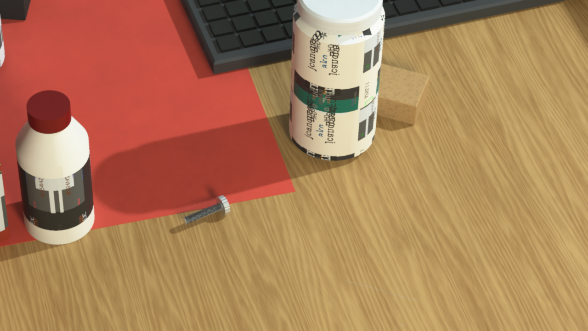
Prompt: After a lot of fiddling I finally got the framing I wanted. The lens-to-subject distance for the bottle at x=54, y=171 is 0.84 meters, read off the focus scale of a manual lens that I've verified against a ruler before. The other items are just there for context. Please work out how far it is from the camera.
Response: 0.84 meters

